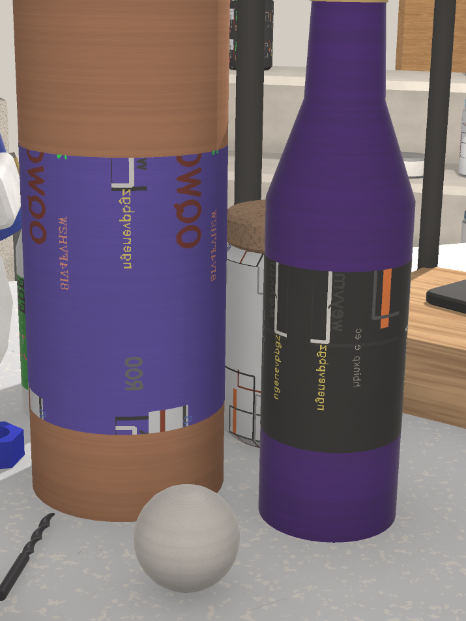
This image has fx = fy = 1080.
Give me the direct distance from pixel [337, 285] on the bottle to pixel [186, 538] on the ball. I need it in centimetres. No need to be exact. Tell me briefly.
About 11 cm, straight-line.

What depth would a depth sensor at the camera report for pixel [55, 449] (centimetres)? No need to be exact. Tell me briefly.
About 46 cm from the camera.

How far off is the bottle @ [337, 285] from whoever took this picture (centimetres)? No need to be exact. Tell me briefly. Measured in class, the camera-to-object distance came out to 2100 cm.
Roughly 42 cm. The 2100 cm figure must have the wrong number or unit.

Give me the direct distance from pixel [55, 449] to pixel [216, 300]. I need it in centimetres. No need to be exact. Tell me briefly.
They're about 9 cm apart.

